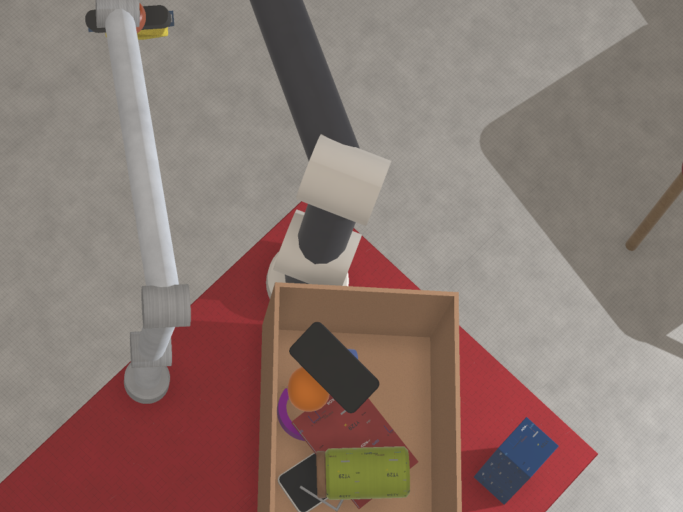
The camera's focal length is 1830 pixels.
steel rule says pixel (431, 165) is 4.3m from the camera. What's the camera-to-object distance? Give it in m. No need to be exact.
4.3m
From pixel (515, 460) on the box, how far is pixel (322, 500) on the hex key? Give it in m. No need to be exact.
0.3m
